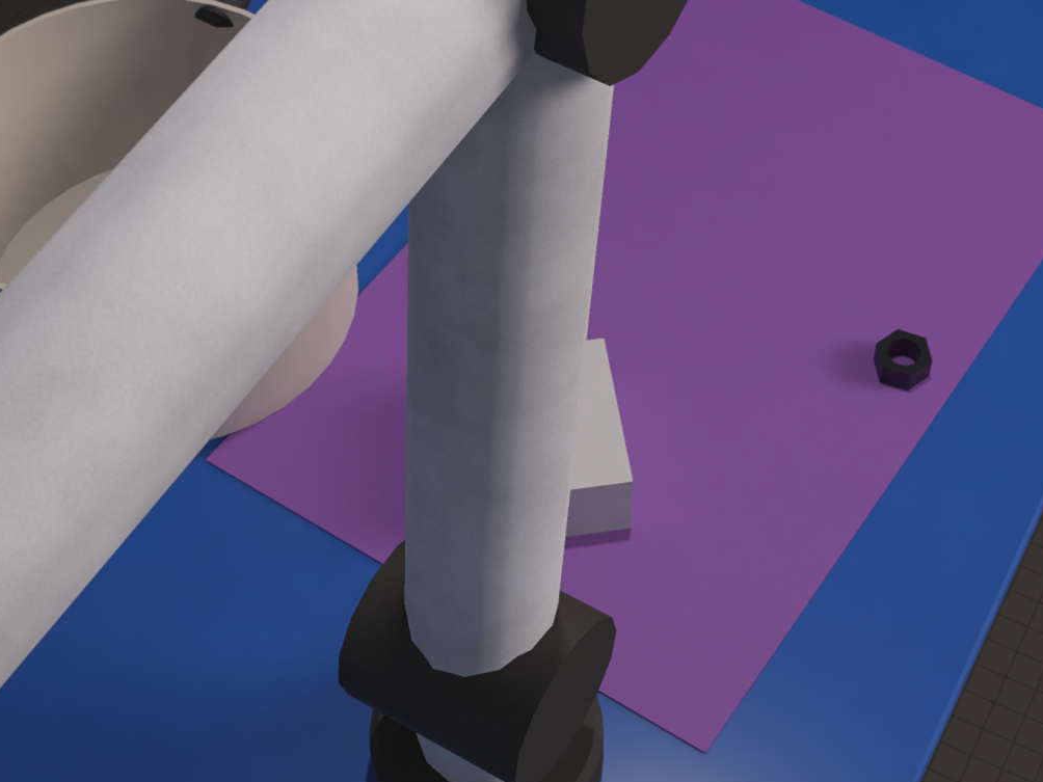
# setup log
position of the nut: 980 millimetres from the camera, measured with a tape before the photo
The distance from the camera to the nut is 980 millimetres.
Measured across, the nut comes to 29 millimetres.
